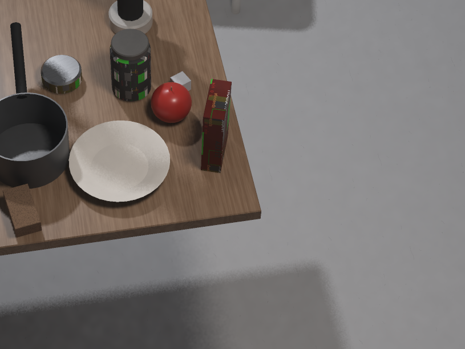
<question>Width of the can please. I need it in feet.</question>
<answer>~0.3 ft</answer>
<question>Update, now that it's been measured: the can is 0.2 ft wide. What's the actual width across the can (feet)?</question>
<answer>0.2 ft</answer>
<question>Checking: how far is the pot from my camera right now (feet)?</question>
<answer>~5.7 ft</answer>
